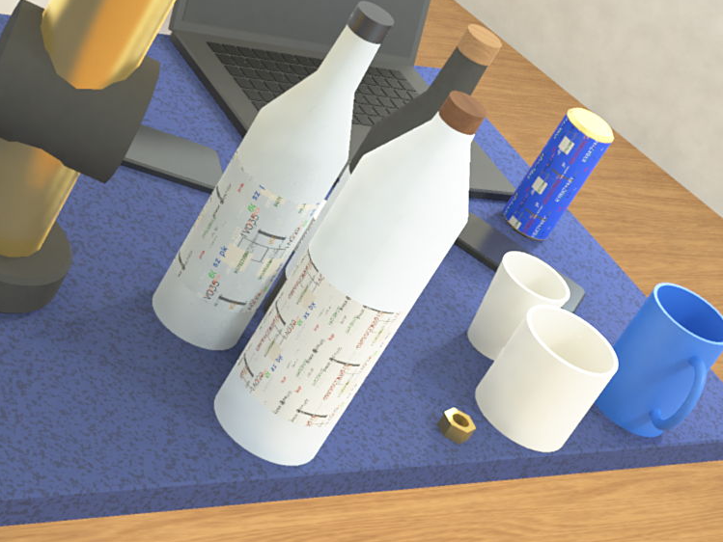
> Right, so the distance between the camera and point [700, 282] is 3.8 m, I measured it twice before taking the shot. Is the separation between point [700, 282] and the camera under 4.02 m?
yep
